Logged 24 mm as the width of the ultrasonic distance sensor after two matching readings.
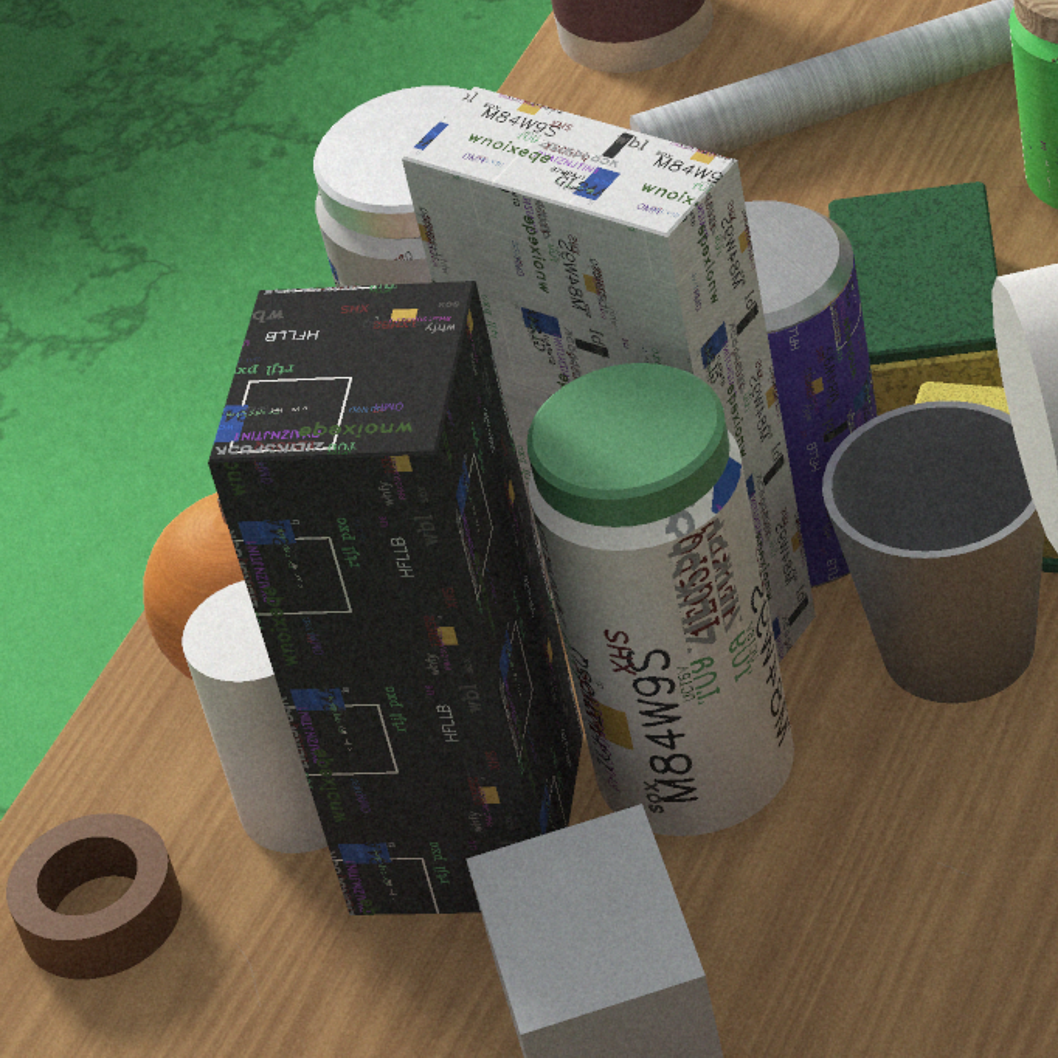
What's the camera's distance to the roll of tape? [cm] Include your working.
True span ≈ 5.0 cm
Edge pixels: (16, 924), (172, 868)
Span in the image = √((172 − 16)² + (924 − 868)²) = 166 px
Focal length ≈ 3570 px
Distance = focal length × true span / span in the image = 3570 × 5.0 / 166 = 107.5 cm
